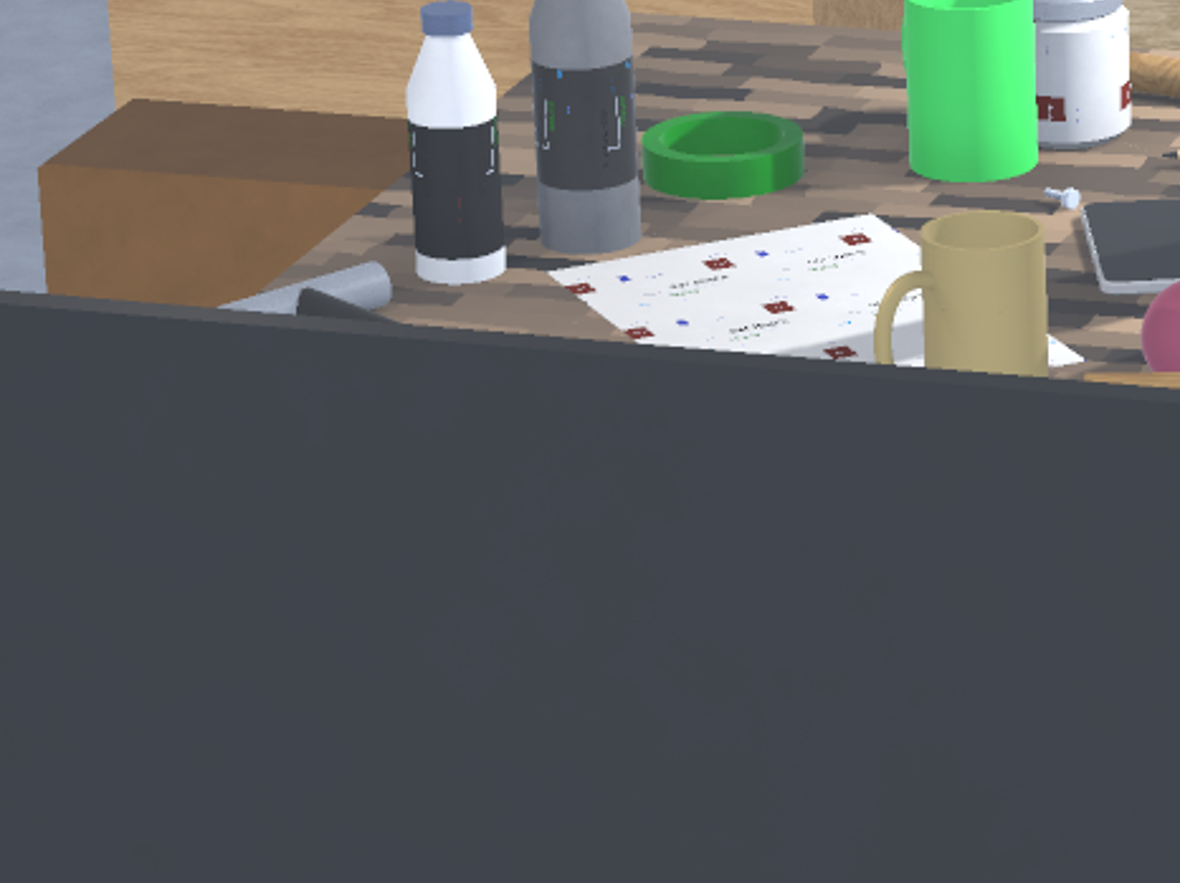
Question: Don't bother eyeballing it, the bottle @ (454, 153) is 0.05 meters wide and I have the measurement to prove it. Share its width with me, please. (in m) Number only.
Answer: 0.05

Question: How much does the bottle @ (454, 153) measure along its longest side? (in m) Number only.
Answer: 0.17

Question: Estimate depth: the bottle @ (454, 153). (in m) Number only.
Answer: 4.38

